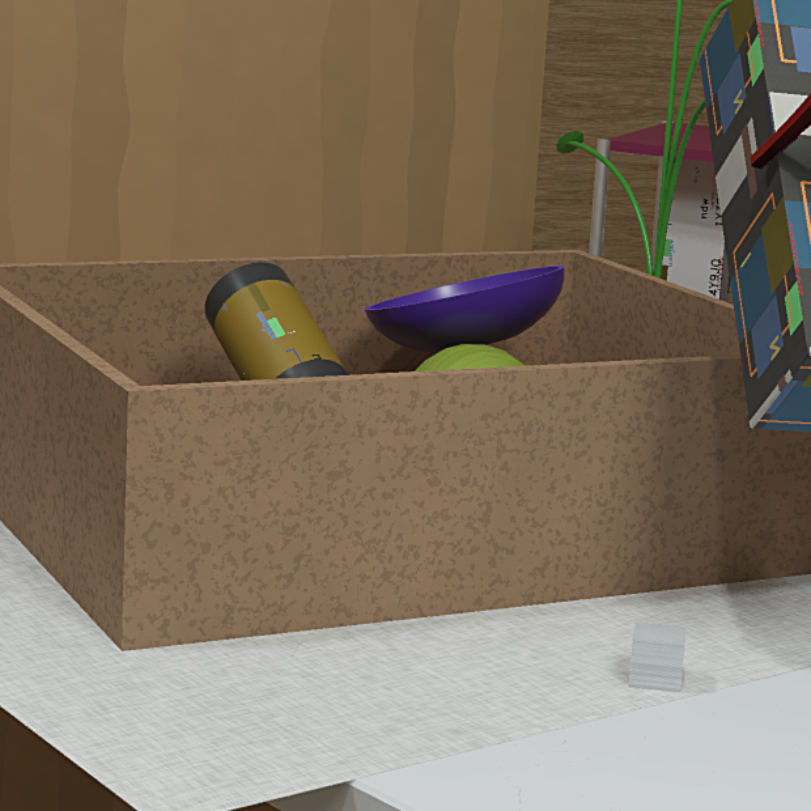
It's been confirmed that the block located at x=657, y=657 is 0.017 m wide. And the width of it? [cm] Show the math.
True span ≈ 1.7 cm (your figure)
Answer: 1.7 cm
